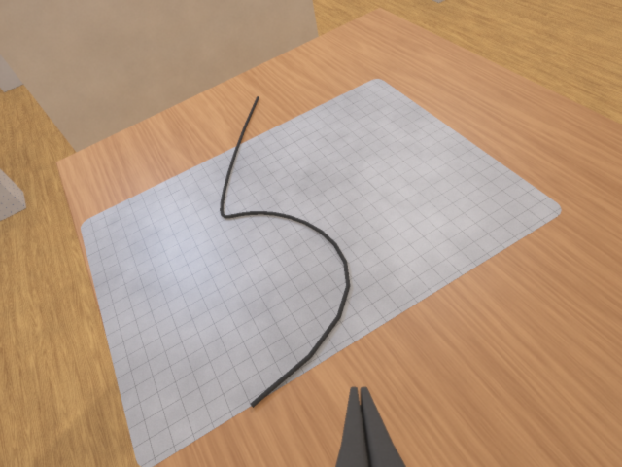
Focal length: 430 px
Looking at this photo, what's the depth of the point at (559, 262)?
343mm

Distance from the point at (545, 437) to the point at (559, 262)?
137mm

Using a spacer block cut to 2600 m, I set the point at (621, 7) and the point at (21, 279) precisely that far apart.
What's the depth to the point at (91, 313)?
1304mm

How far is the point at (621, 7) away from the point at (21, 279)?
Roughly 2564mm. The 2600 m figure must have the wrong number or unit.

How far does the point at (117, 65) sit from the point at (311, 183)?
511mm

